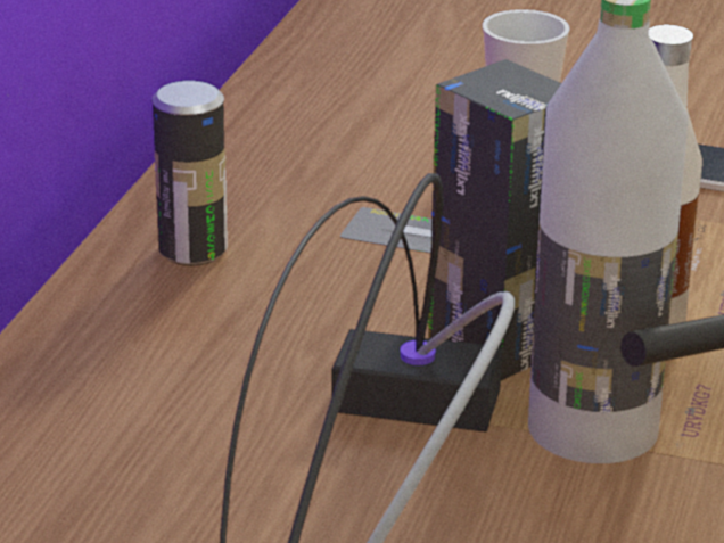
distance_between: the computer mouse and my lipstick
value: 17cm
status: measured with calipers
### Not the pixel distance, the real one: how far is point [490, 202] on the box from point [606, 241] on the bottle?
13cm

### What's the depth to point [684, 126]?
129cm

